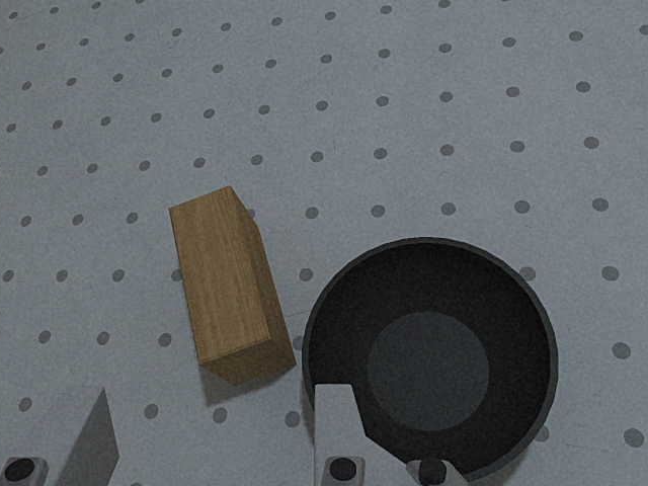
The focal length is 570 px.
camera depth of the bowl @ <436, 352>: 0.268 m
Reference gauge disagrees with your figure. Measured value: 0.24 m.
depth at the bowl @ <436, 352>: 0.24 m
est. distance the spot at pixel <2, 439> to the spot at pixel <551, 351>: 0.247 m
